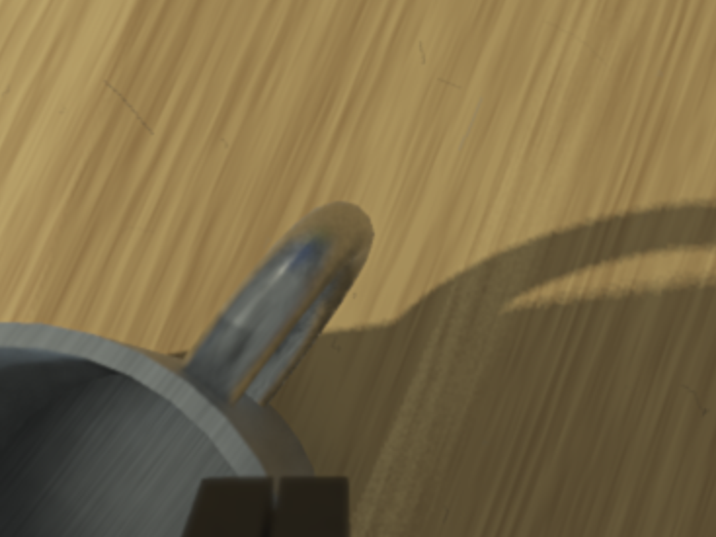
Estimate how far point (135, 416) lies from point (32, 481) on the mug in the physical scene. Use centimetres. 2.4 centimetres
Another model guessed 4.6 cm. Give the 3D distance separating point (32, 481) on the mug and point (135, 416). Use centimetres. 2.4 centimetres
